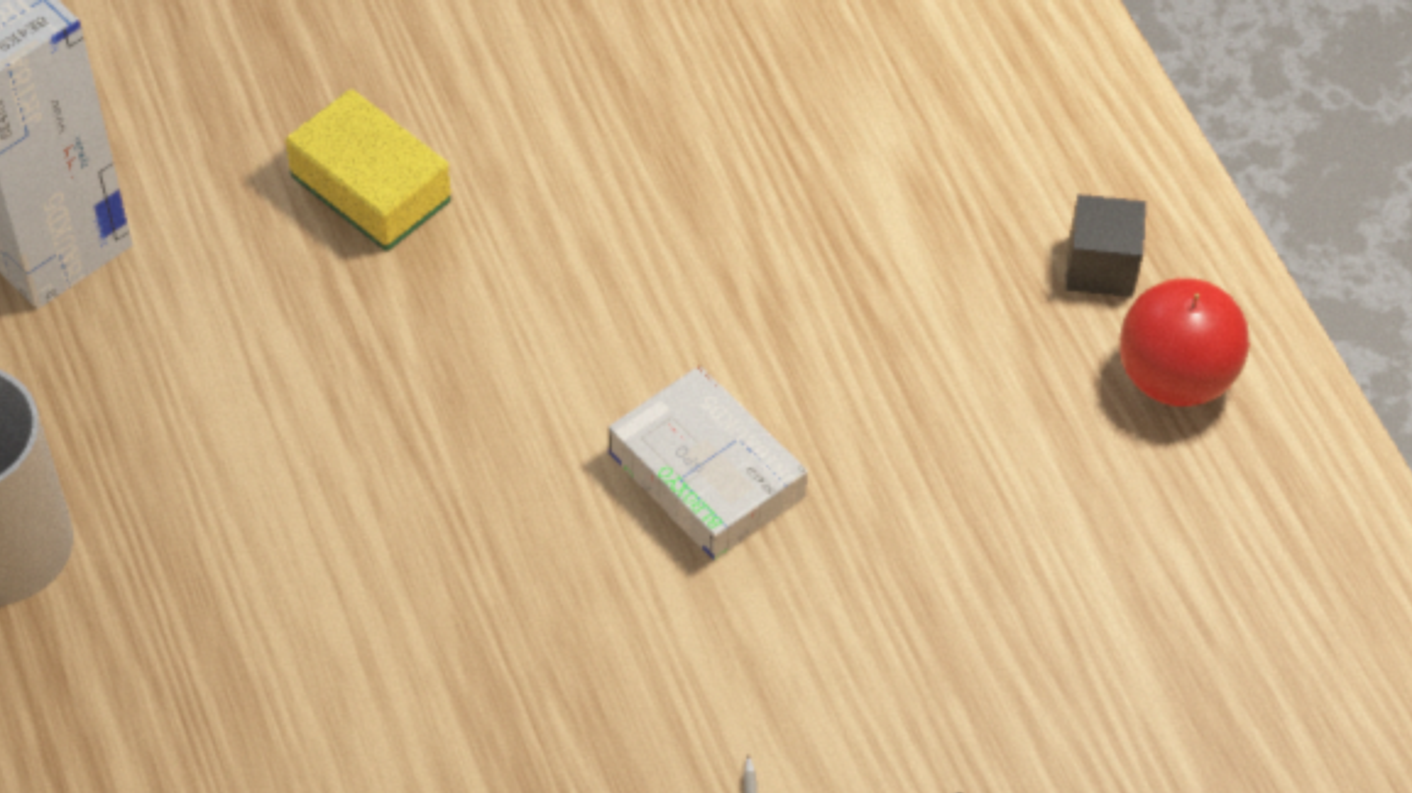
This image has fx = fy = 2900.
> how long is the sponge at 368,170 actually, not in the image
0.09 m
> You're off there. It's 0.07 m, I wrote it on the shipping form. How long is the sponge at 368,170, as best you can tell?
0.07 m
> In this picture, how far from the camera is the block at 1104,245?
1.28 m
